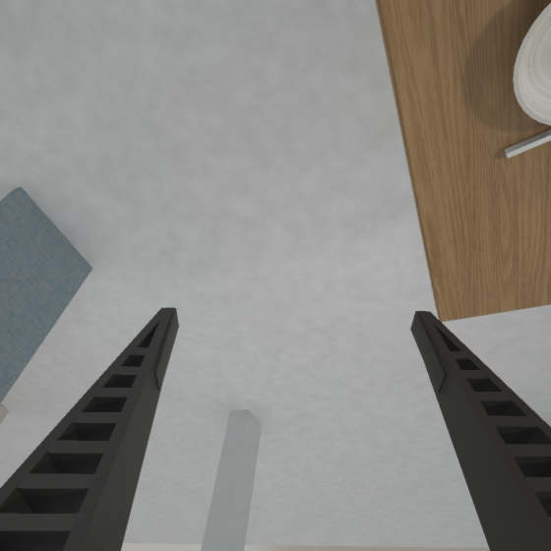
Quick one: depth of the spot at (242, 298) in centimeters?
approx. 173cm

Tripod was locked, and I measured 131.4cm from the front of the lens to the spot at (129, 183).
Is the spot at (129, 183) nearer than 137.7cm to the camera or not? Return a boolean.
true

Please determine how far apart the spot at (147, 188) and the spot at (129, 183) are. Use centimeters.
approx. 5.9cm

